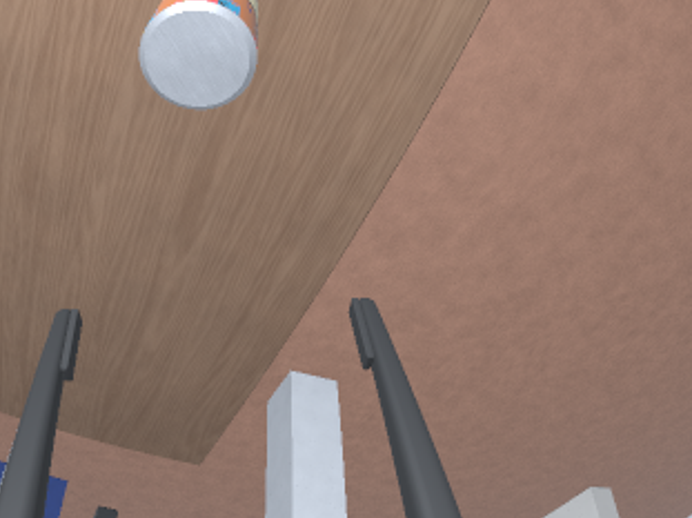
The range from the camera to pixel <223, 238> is 52.1 cm.
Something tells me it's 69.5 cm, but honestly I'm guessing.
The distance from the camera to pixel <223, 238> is 52.1 cm.
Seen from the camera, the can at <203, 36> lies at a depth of 27.3 cm.
